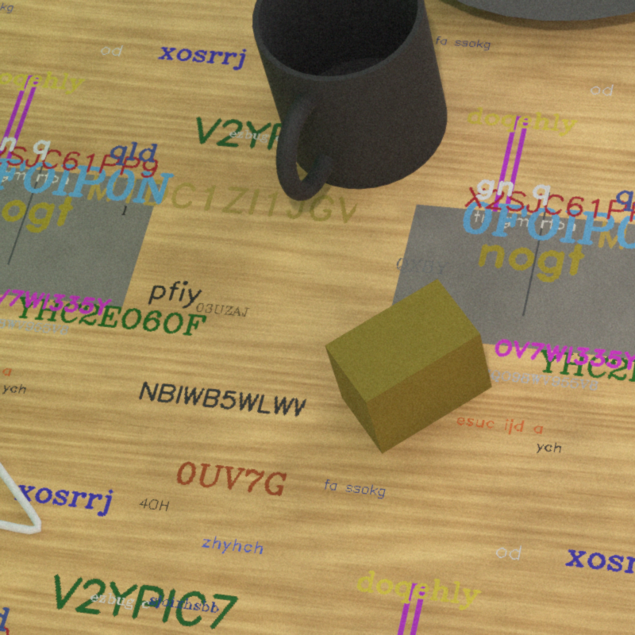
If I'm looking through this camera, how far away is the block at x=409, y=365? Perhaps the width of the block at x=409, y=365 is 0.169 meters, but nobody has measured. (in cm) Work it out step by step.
Actual size ≈ 7.4 cm
Edges: (346, 403), (474, 326)
Size in pixels = √((474 - 346)² + (403 - 326)²) = 149 px
Focal length ≈ 2350 px
Depth = focal length · actual size / size in pixels = 2350 · 7.4 / 149 = 116.7 cm
